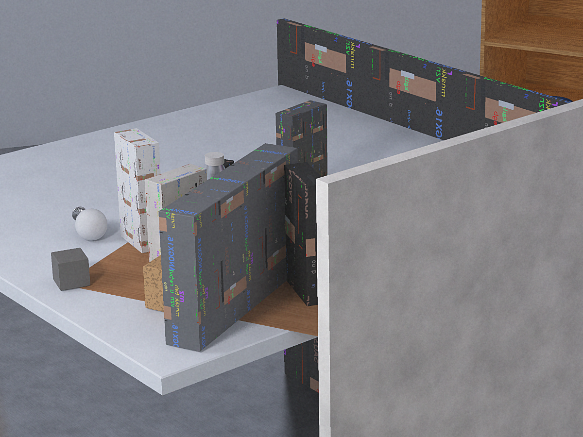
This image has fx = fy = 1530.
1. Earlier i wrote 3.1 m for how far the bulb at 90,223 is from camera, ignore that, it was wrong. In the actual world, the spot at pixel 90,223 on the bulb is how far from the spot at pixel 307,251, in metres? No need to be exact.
around 0.4 m
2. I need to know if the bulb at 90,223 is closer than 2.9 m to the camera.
yes
